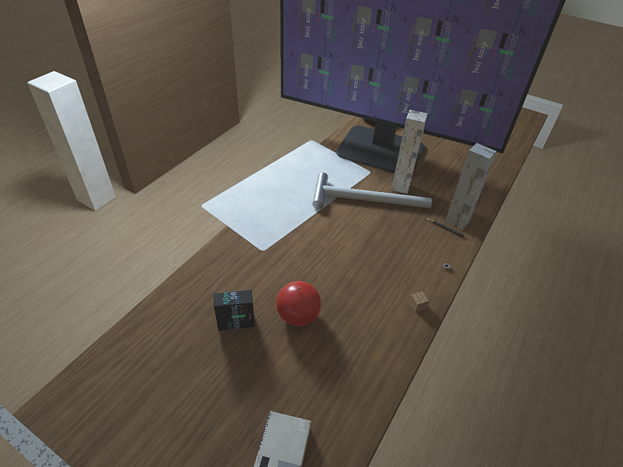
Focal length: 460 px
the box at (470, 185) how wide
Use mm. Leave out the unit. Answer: 50
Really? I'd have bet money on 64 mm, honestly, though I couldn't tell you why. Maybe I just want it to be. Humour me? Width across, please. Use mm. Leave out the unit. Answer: 50
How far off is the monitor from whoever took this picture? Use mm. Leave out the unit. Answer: 1090
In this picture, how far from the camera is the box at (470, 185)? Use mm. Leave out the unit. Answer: 990
